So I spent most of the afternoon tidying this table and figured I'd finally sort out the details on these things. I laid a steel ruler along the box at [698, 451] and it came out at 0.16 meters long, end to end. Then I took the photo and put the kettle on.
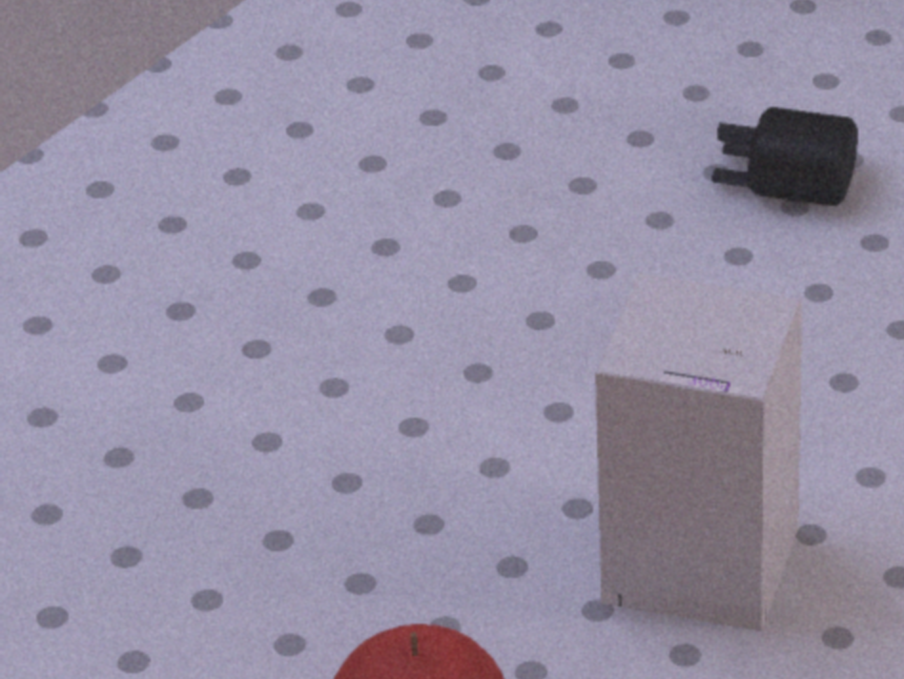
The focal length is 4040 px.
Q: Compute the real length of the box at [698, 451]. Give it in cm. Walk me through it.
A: Real size = 16.0 cm (from the question)
There's nothing to calculate: the length is 16.0 cm.
